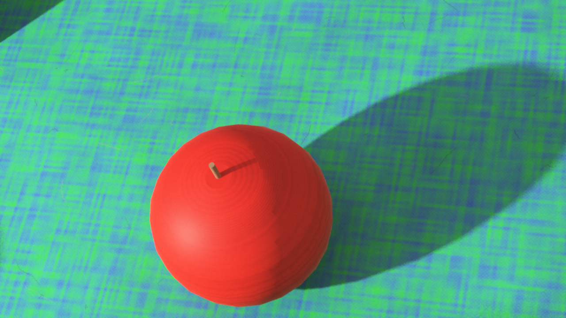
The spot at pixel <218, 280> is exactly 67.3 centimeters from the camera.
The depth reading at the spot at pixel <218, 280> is 67.3 centimeters.
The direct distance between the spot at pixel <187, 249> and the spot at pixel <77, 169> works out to 17 centimeters.
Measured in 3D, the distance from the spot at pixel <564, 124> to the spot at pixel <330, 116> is 14.6 centimeters.
